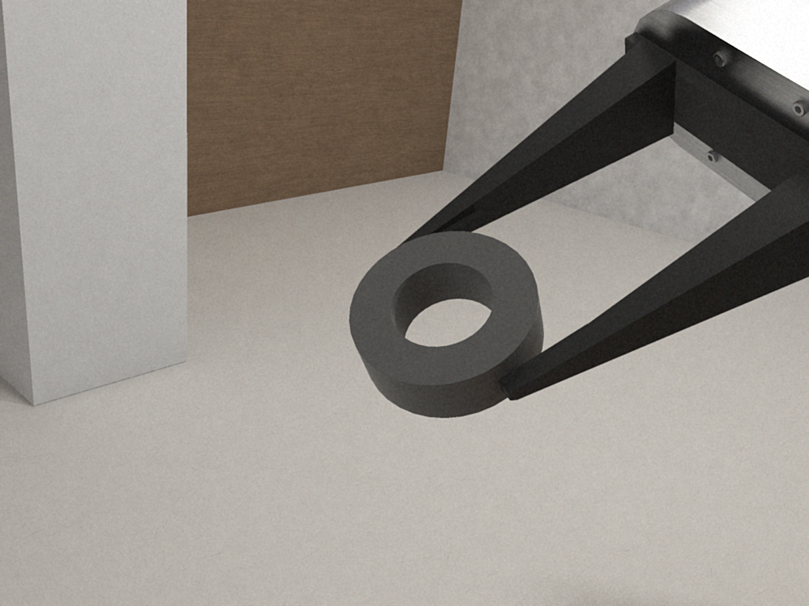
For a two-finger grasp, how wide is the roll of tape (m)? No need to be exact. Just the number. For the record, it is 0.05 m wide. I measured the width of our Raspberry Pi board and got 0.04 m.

0.05

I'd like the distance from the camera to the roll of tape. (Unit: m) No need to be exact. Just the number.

0.24

